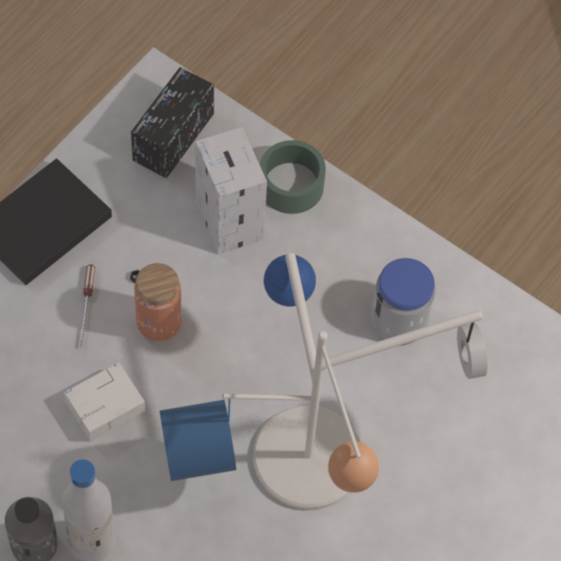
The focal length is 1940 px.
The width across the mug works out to 0.08 m.
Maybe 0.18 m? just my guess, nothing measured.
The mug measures 0.08 m across.
